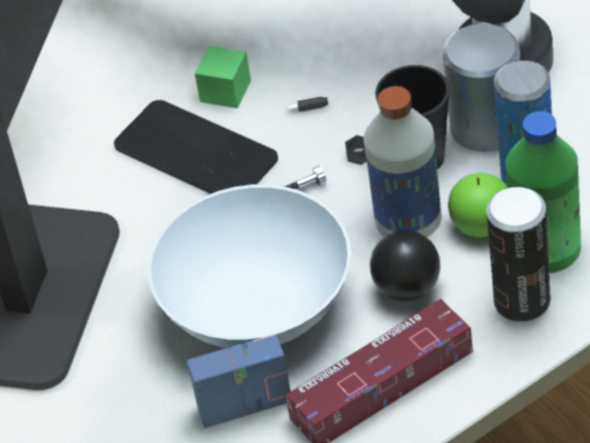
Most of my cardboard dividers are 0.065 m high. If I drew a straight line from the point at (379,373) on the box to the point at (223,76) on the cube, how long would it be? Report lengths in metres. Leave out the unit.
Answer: 0.4
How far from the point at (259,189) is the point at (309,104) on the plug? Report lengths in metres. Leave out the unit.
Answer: 0.2
